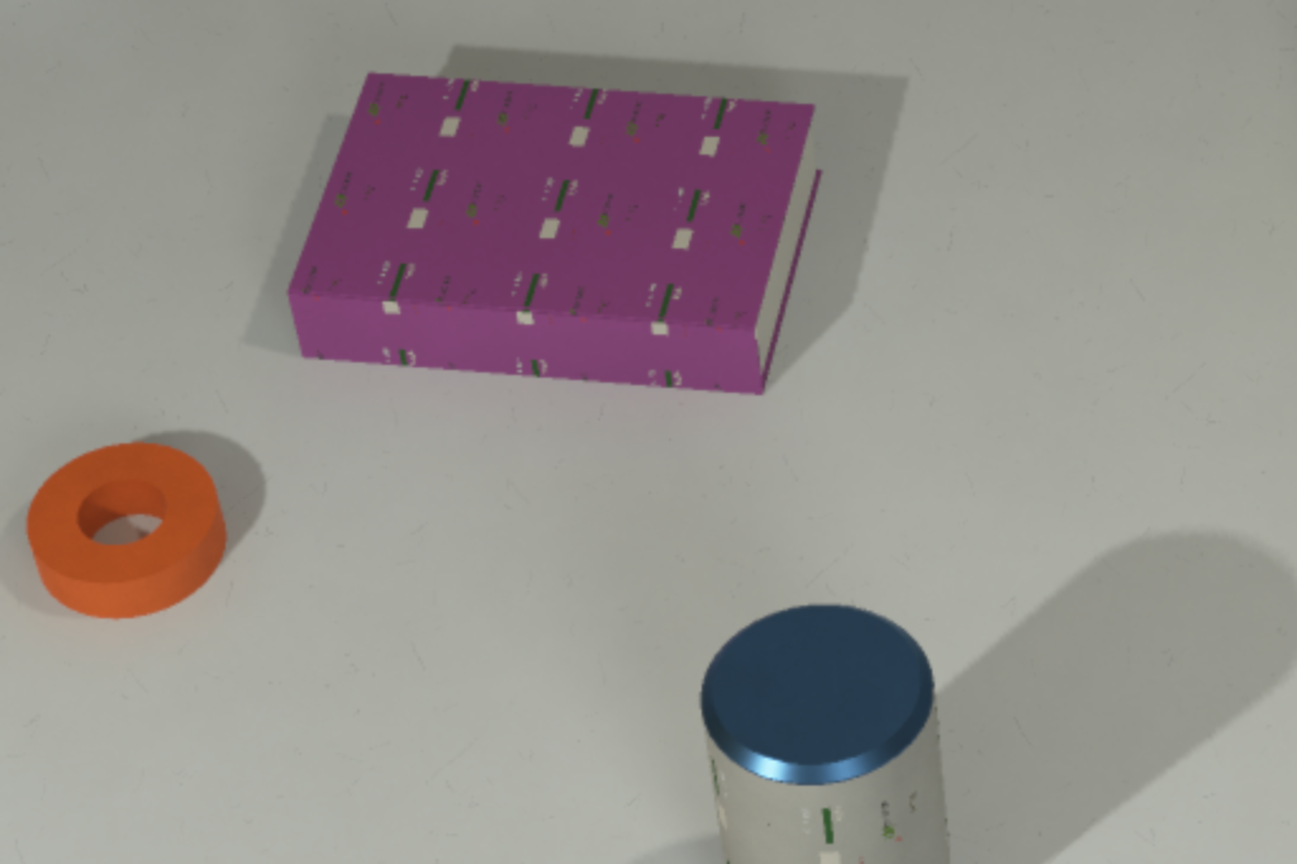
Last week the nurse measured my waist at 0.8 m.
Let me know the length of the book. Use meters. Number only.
0.18
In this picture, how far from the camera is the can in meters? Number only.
1.39
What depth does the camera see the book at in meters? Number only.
1.66
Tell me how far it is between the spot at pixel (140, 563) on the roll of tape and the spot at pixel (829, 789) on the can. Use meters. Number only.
0.32
